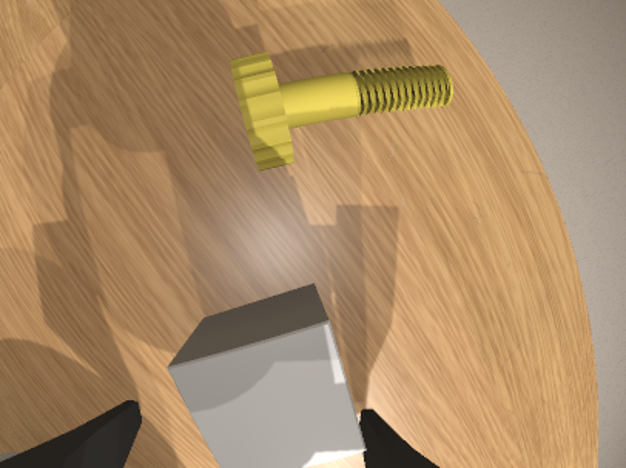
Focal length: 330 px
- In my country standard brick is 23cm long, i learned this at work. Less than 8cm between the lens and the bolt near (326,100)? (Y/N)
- N
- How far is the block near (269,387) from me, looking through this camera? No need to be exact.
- 8cm
